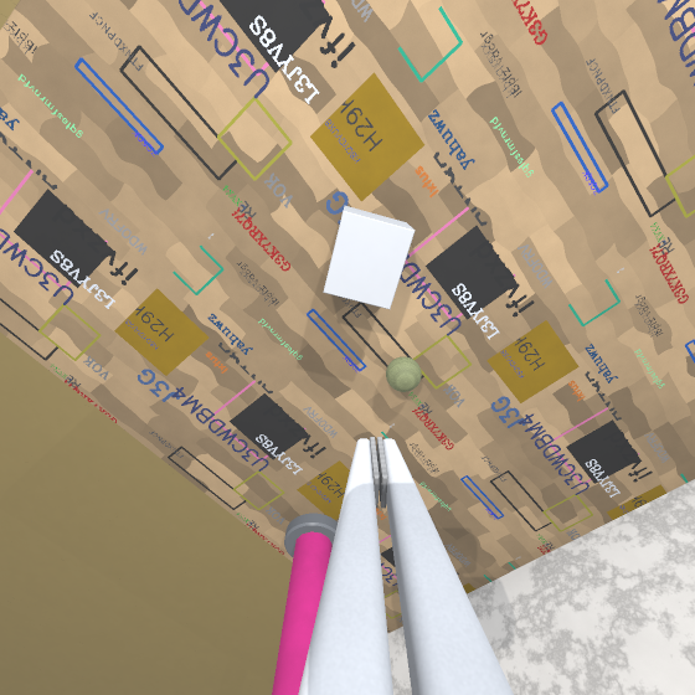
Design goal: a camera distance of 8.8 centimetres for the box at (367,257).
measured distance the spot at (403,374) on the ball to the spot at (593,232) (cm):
25.8
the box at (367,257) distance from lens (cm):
38.7
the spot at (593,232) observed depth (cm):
43.8
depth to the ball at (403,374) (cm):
46.6
